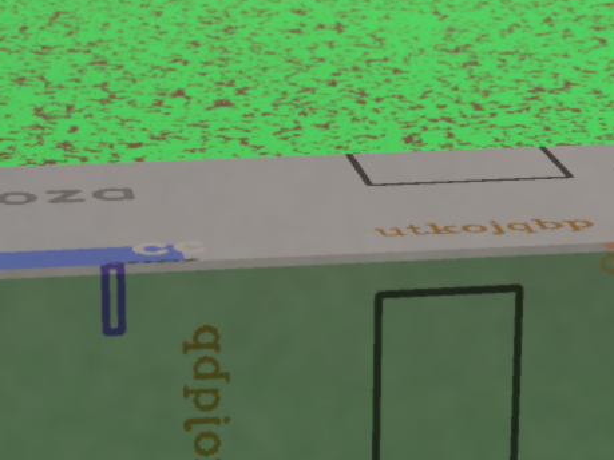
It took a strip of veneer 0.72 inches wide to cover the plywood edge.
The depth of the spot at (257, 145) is 19 inches.
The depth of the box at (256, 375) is 11 inches.
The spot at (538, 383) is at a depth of 12 inches.
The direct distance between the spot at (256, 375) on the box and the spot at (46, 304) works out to 1 inch.
